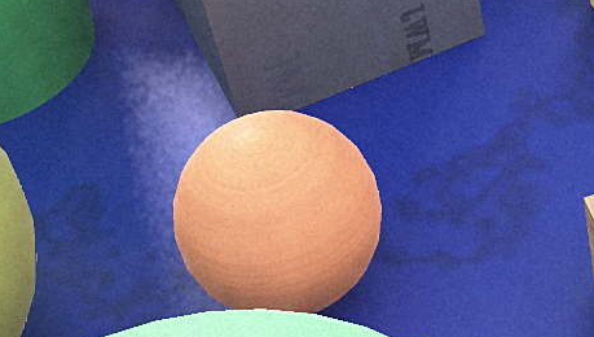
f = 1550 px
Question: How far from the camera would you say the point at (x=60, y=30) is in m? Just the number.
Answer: 0.395

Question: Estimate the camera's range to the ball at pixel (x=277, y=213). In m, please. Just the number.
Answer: 0.299

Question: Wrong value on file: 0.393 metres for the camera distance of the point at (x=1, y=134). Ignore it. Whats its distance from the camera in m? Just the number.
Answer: 0.396

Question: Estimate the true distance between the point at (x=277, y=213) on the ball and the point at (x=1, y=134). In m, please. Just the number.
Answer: 0.122

